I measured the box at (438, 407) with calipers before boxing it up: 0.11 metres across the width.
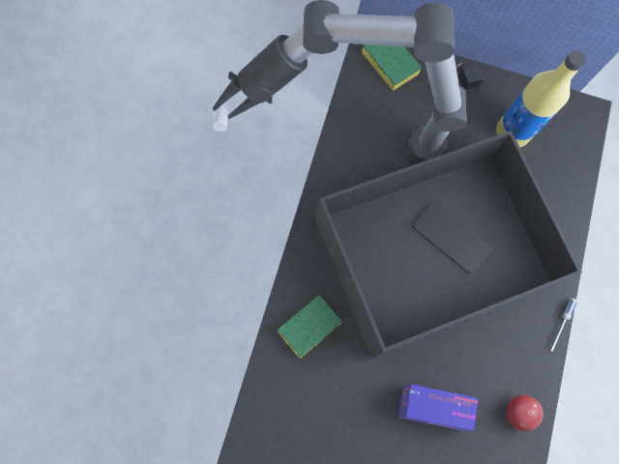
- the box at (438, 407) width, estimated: 0.11 metres
